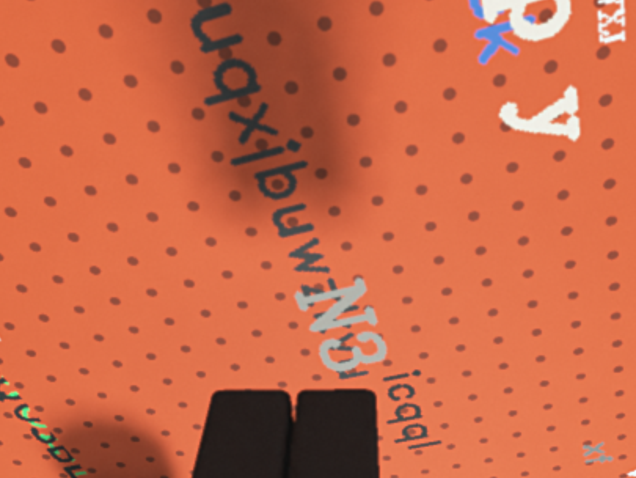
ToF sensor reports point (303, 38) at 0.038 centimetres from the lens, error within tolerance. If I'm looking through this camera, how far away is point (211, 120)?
10 centimetres

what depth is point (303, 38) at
About 10 centimetres, going by the photo. Is 0.038 centimetres a typo?

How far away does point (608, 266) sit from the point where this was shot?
12 centimetres

